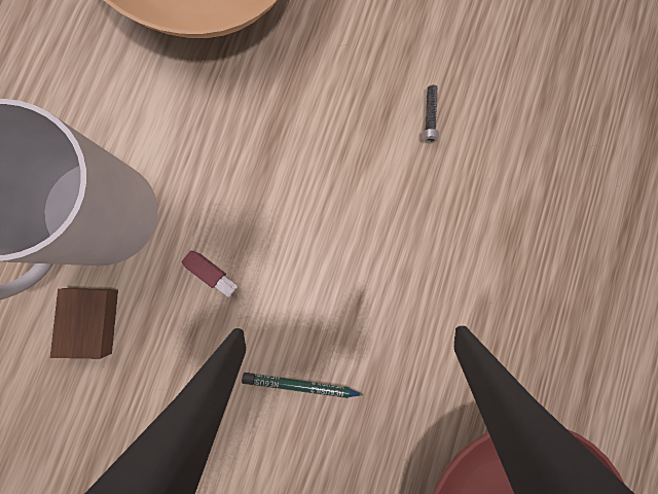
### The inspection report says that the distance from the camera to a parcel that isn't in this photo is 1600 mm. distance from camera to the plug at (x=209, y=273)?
Approximately 289 mm.

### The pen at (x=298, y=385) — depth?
Approximately 294 mm.

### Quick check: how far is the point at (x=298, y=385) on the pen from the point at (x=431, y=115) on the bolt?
Approximately 271 mm.

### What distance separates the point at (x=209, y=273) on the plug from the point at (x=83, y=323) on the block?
Approximately 101 mm.

